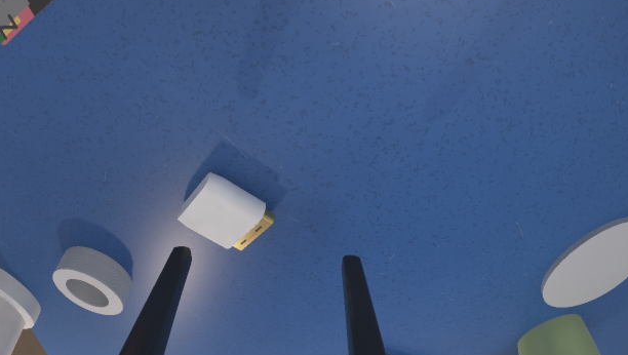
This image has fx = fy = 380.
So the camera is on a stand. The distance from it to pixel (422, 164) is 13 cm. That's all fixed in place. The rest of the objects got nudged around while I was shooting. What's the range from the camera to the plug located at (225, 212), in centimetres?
13.4 cm
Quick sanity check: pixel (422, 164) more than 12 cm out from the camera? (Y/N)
Y
